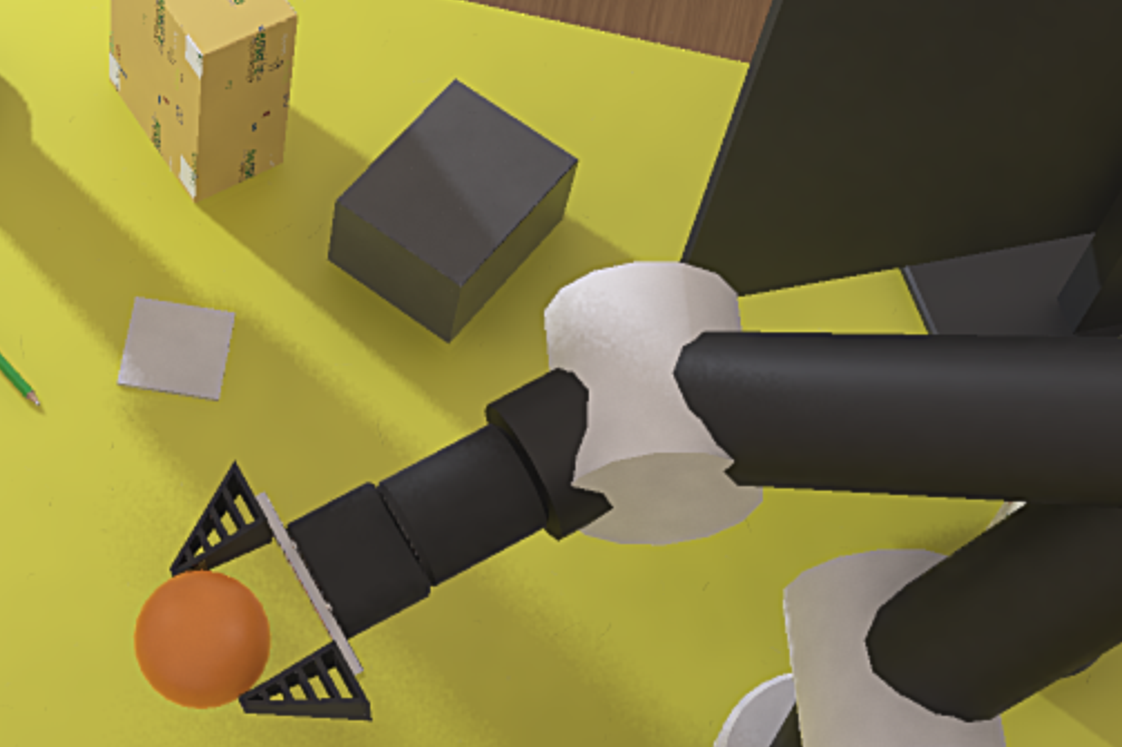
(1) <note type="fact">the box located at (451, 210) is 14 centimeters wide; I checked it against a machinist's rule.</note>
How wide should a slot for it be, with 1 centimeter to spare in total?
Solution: 15 centimeters
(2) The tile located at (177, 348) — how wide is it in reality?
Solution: 6 centimeters
